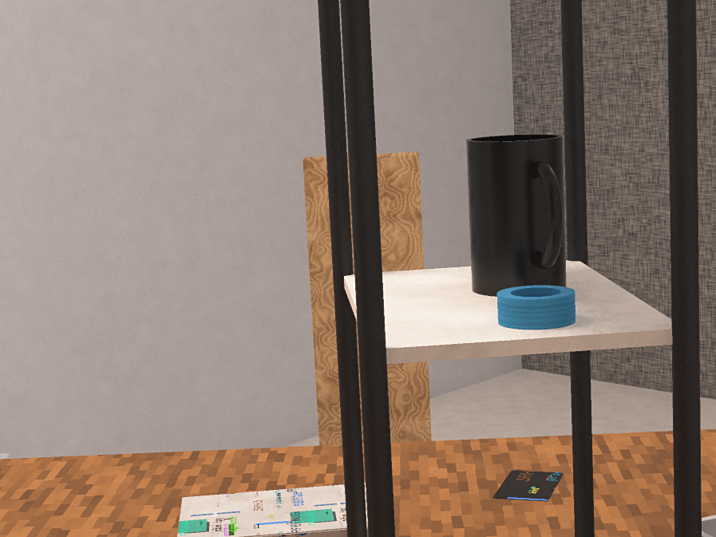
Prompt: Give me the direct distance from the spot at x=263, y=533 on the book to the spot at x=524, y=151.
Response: 16.6 in

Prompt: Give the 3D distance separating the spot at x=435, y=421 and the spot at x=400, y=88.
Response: 47.4 in

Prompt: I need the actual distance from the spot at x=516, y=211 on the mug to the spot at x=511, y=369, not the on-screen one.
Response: 179.5 in

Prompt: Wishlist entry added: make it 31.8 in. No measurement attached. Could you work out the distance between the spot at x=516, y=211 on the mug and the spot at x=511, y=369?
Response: 179.5 in

